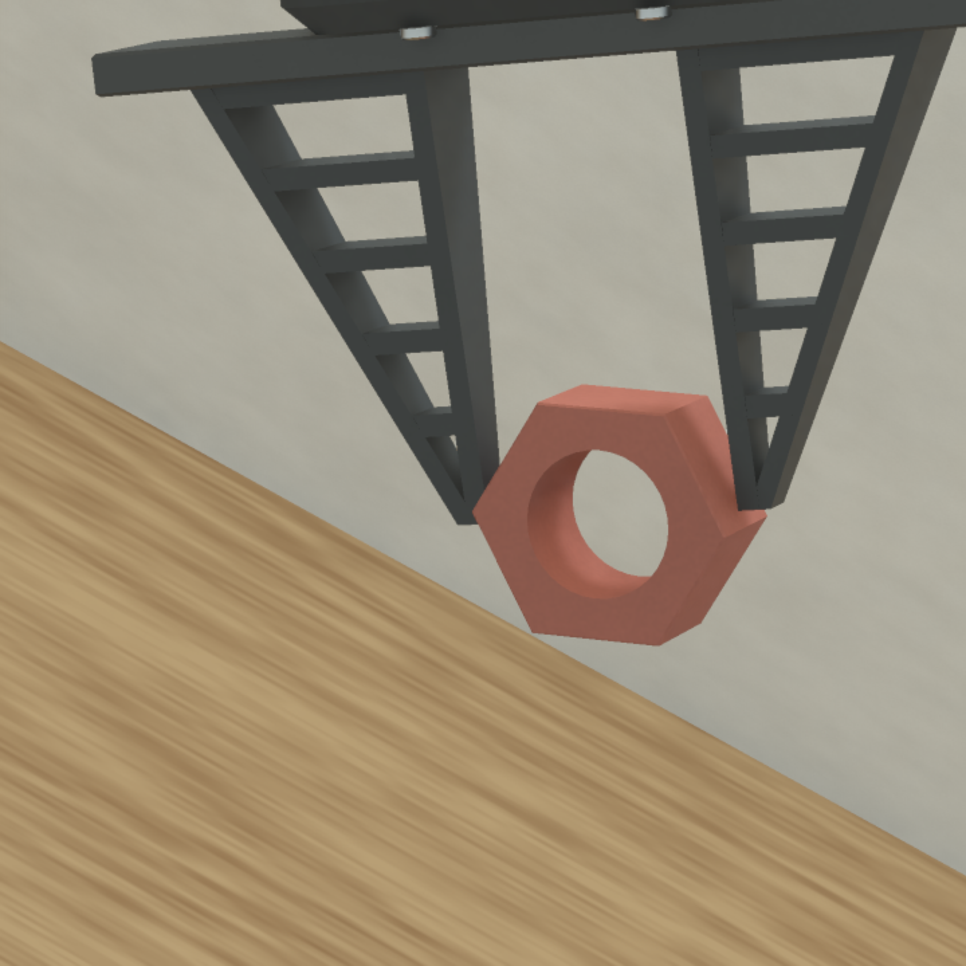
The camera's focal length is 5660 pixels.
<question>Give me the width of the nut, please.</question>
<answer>35 millimetres</answer>
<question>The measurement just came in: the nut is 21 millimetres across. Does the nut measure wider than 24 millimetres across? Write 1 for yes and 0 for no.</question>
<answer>0</answer>
